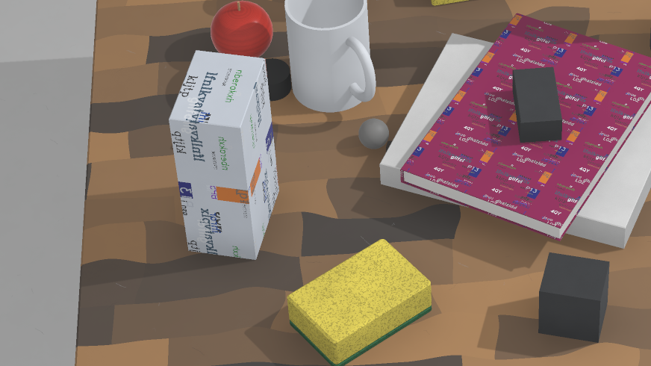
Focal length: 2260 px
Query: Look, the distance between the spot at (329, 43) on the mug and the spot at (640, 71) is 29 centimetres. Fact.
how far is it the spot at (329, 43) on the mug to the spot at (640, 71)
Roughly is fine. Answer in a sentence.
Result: It comes to 29 centimetres.
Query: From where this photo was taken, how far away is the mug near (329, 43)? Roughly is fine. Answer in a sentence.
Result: That's 208 centimetres.
